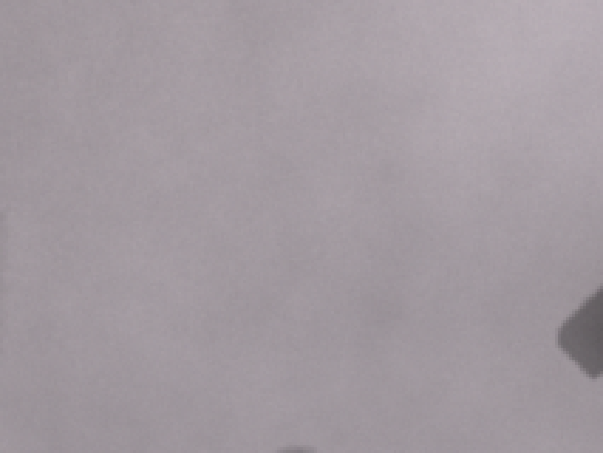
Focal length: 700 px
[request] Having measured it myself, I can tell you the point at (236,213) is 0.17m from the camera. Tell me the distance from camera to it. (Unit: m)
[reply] 0.17m
